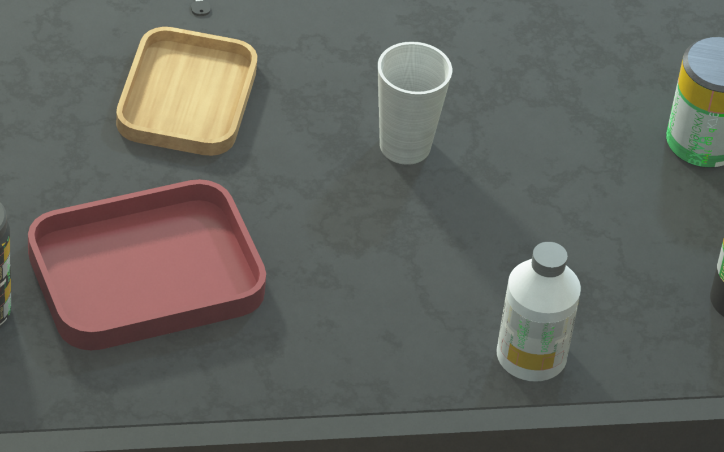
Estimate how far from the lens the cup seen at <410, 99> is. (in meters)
2.67
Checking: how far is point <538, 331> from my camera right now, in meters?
2.52
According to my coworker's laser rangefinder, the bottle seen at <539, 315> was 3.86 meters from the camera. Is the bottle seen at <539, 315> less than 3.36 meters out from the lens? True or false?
false
